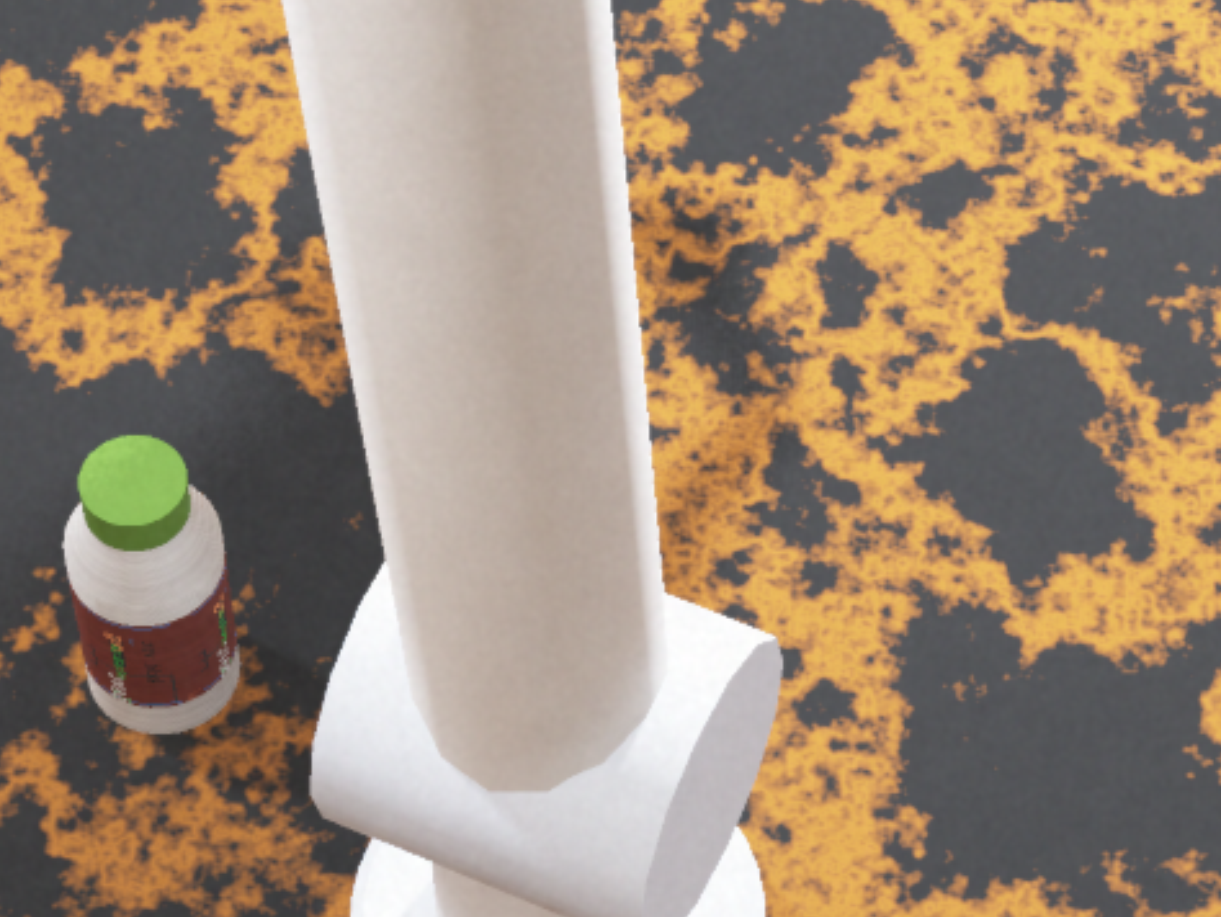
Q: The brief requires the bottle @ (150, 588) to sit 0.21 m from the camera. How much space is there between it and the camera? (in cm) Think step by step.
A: Real span ≈ 4.2 cm
Edge pixels: (74, 597), (224, 572)
Span in the image = sqrt((224 - 74)^2 + (597 - 572)^2) = 152 px
Focal length ≈ 5440 px
Distance from the camera = focal length * real span / span in the image = 5440 * 4.2 / 152 = 150.3 cm
